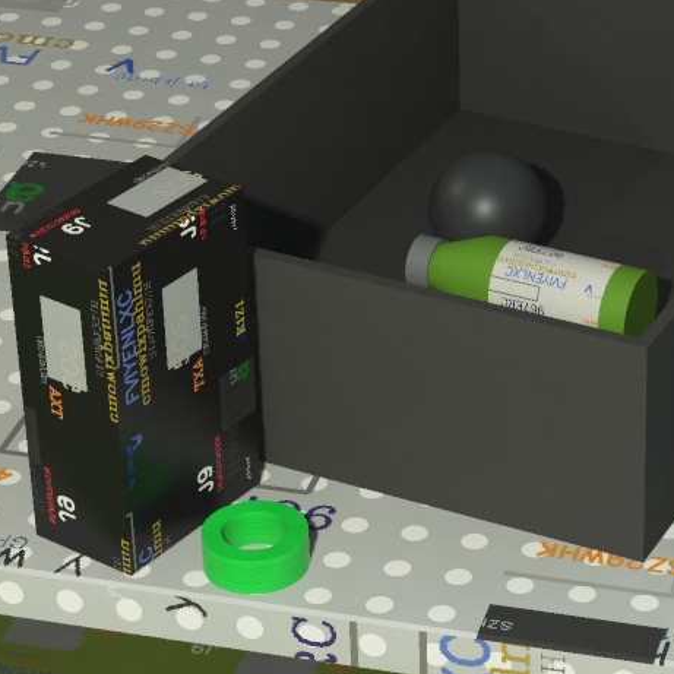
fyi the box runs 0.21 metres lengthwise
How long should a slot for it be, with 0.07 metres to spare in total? 0.28 metres.
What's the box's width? Around 0.13 metres.
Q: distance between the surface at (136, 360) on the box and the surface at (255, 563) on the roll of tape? Around 0.12 metres.
